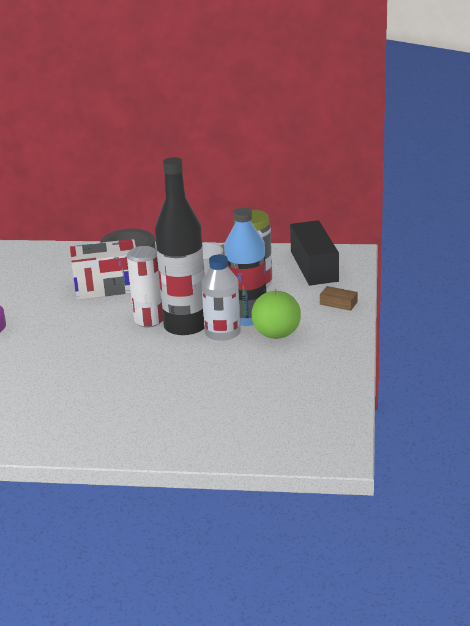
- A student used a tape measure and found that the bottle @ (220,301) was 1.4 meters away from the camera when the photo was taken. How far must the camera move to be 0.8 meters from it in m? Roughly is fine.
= 0.6
